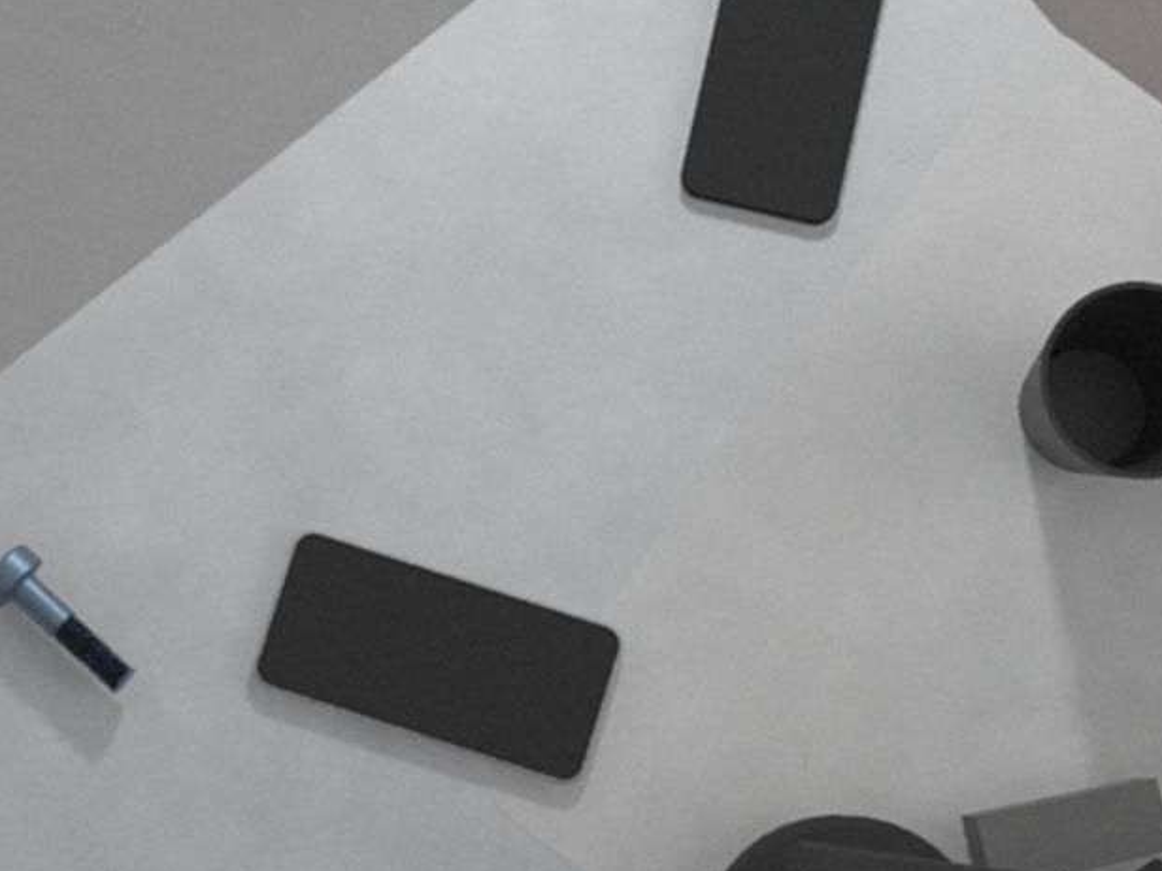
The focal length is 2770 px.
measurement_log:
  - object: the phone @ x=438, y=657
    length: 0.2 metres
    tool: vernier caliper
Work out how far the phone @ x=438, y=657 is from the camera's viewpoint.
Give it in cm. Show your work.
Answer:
Actual span: about 20.0 cm, as given
Endpoints: (271, 603), (604, 710)
Span in the image = sqrt((604 - 271)^2 + (710 - 603)^2) = 350 px
Depth = focal length * actual span / span in the image = 2770 * 20.0 / 350 = 158.3 cm
